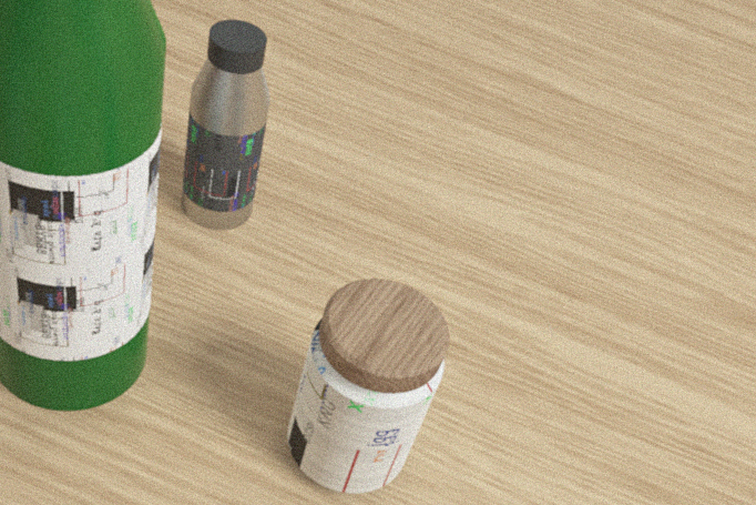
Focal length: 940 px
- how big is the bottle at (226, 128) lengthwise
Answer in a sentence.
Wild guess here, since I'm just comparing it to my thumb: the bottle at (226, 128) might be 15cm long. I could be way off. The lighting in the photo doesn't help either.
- Along its longest axis, the bottle at (226, 128) measures 12.3cm.
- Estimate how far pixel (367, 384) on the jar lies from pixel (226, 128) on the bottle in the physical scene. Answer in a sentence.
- Taking depth into account, pixel (226, 128) on the bottle and pixel (367, 384) on the jar are 18.4cm apart.
